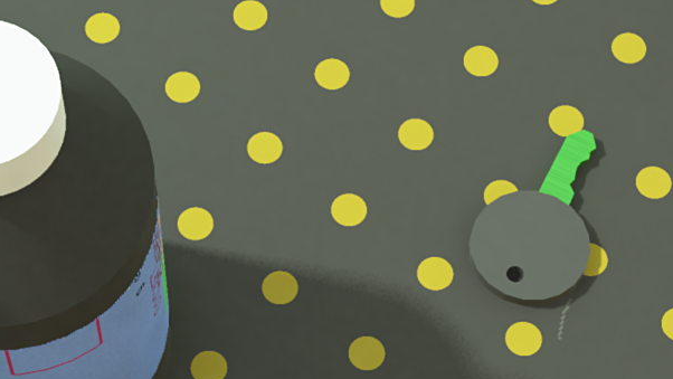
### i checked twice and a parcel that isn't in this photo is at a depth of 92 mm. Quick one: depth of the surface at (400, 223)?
557 mm

